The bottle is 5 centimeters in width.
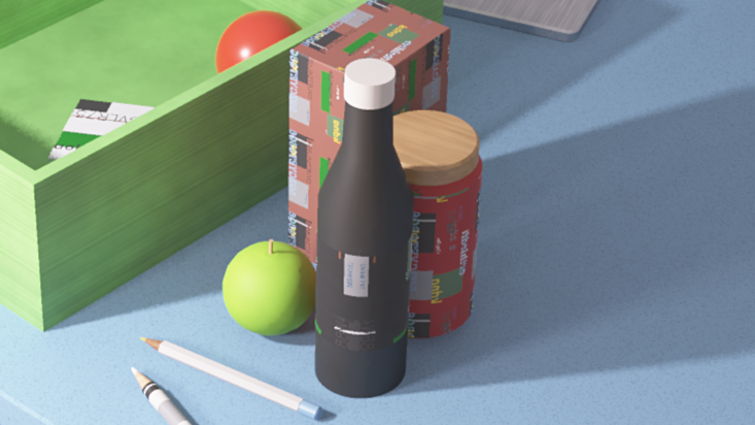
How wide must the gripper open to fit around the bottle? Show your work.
True size ≈ 5.0 cm (from the question)
So the width is 5.0 cm.
